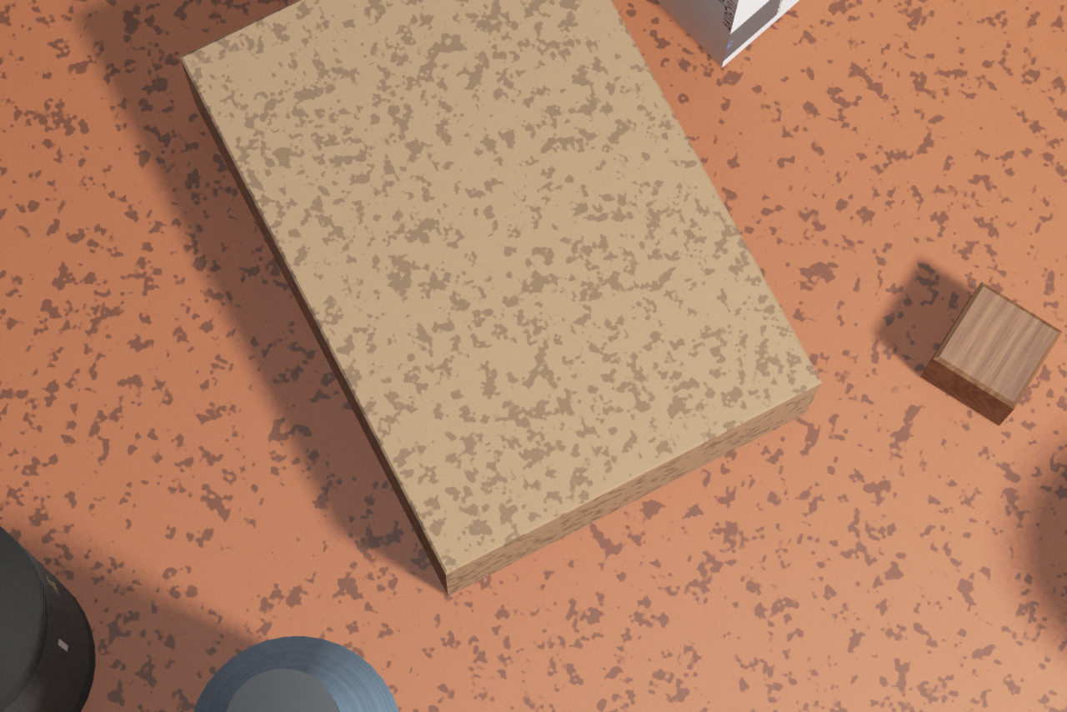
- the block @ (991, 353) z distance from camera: 89.3 cm
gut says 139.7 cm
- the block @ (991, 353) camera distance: 89.3 cm
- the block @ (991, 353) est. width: 3 cm
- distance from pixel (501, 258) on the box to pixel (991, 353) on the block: 15.9 cm
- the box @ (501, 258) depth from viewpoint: 87.7 cm
